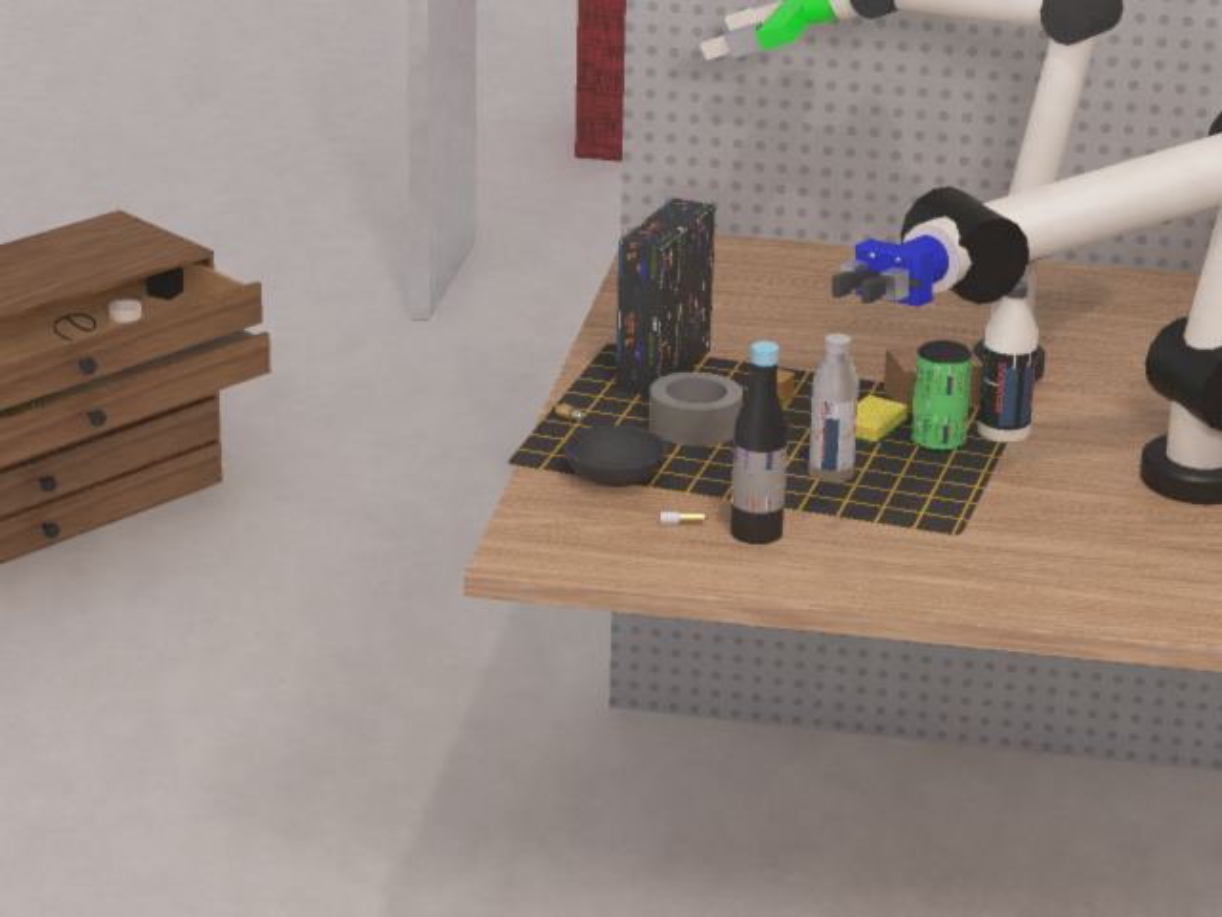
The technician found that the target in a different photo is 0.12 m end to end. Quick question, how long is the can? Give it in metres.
0.13 m
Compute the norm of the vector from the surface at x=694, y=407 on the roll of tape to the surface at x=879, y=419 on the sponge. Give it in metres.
0.23 m
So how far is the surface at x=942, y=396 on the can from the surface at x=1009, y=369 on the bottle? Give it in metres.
0.09 m
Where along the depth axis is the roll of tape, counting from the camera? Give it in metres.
3.65 m
